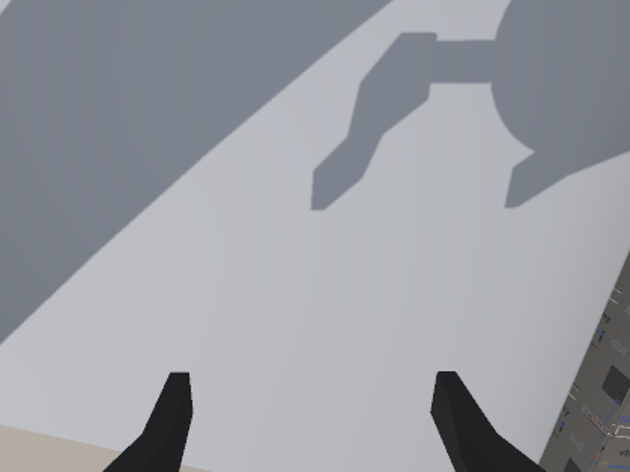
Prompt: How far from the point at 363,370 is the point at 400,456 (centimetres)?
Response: 6.1 centimeters

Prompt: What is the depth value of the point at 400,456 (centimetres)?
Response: 24.6 centimeters

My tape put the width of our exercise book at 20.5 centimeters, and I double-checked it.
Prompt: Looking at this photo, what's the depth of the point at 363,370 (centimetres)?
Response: 22.5 centimeters

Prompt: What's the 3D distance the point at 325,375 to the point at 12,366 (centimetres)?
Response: 15.8 centimeters

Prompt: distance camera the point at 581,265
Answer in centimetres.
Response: 21.5 centimeters

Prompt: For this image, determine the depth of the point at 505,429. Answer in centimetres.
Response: 24.5 centimeters

